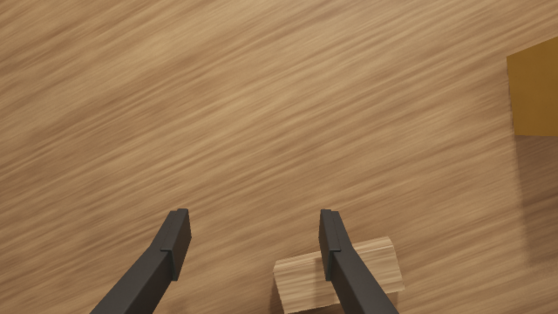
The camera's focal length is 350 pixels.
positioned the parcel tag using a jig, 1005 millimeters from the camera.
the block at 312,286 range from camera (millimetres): 191
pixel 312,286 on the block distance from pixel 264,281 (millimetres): 35
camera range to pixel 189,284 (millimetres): 219
